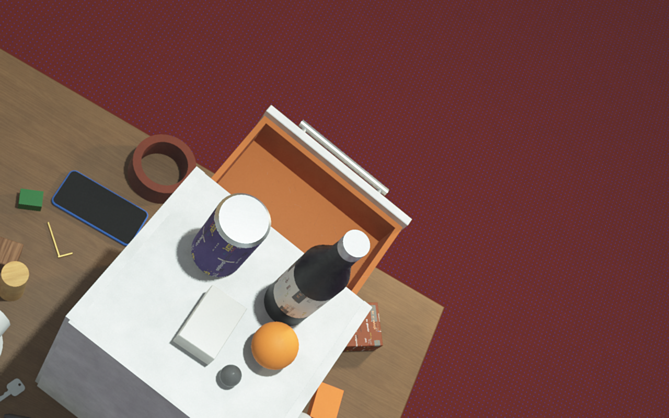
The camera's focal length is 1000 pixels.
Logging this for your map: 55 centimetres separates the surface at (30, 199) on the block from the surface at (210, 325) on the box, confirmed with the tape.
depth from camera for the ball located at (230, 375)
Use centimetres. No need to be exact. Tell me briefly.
It's 124 centimetres away.
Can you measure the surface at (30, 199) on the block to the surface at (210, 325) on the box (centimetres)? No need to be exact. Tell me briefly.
The stated value is 55 centimetres.
